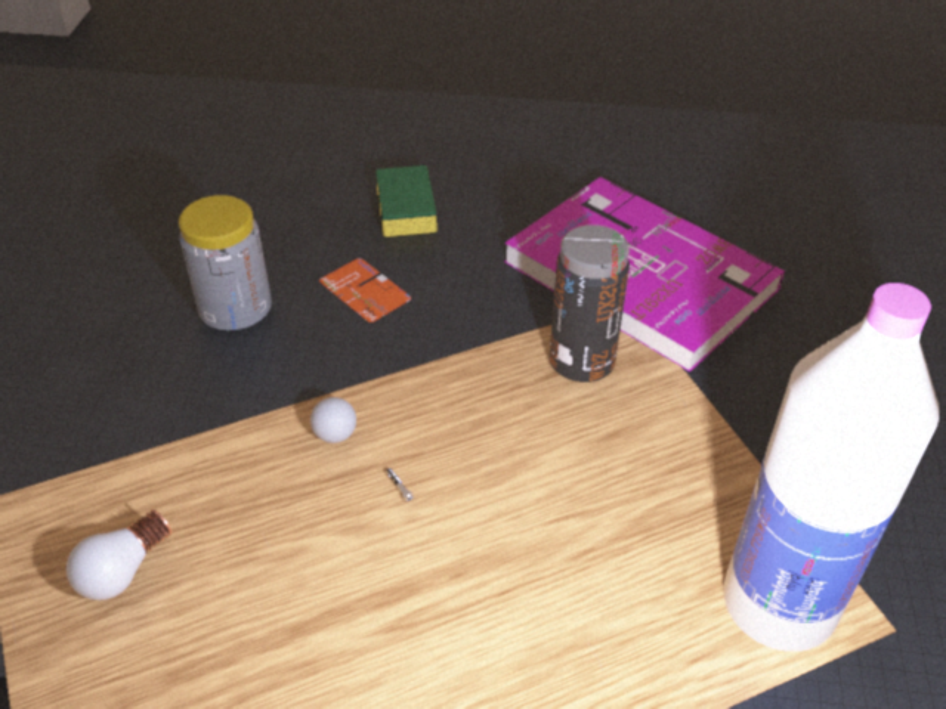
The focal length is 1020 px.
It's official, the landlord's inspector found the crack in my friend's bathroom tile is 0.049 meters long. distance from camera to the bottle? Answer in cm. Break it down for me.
Physical span ≈ 8.5 cm
Edges: (774, 433), (901, 497)
Apparent span = √((901 - 774)² + (497 - 433)²) = 142 px
Depth = focal length × physical span / apparent span = 1020 × 8.5 / 142 = 61.1 cm
